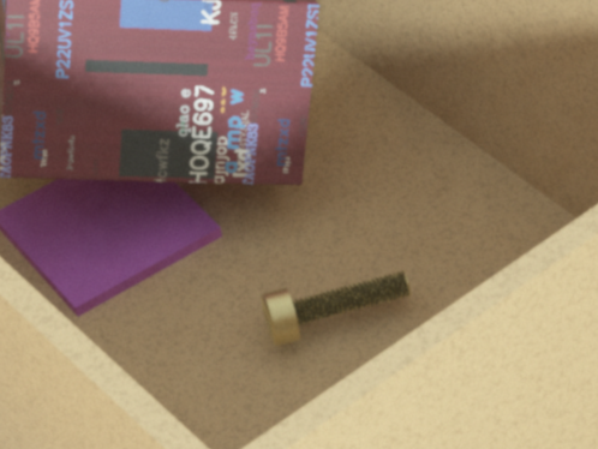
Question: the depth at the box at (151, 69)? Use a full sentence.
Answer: Measured from the camera, the box at (151, 69) is 105.2 centimeters away.

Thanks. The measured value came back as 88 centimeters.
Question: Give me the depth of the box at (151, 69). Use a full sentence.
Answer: Seen from the camera, the box at (151, 69) lies at a depth of 88 centimeters.

